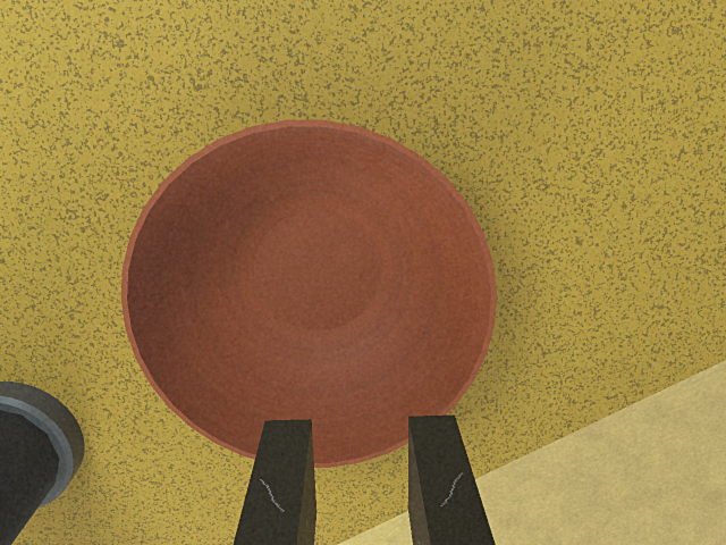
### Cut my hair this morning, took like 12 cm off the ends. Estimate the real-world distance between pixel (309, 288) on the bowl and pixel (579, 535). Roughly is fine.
Between pixel (309, 288) on the bowl and pixel (579, 535), the distance is 122 cm.

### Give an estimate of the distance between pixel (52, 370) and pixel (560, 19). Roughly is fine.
The direct distance between pixel (52, 370) and pixel (560, 19) works out to 37 cm.

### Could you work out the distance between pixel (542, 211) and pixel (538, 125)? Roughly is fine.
Straight-line distance, pixel (542, 211) to pixel (538, 125): 5 cm.

